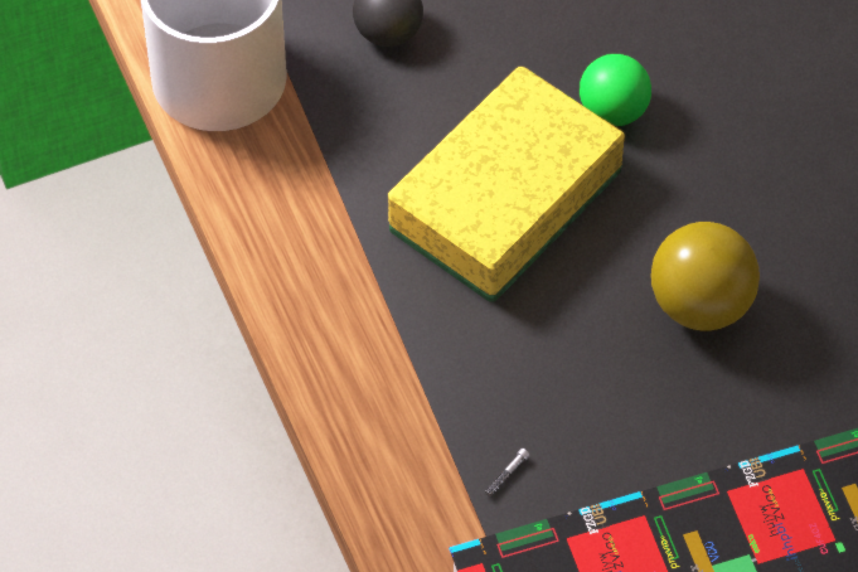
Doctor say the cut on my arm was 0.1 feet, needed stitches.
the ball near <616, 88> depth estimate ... 5.1 feet
